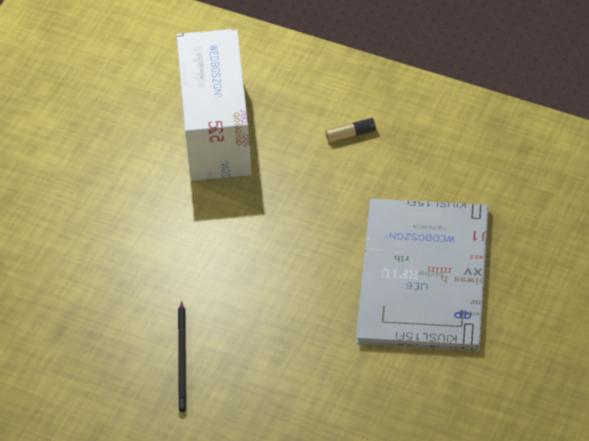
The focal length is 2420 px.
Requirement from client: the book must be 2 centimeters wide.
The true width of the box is 6 centimeters.
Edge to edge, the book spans 12 centimeters.
